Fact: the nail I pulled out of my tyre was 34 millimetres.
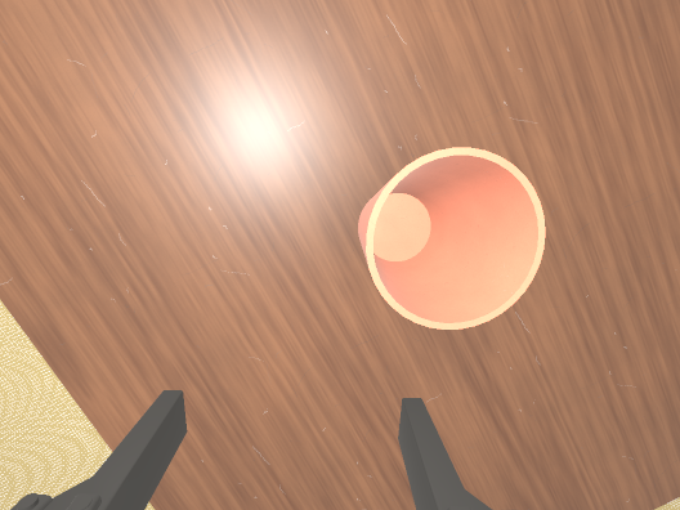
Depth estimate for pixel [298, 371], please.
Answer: 238 millimetres
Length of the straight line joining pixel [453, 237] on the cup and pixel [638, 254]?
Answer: 159 millimetres
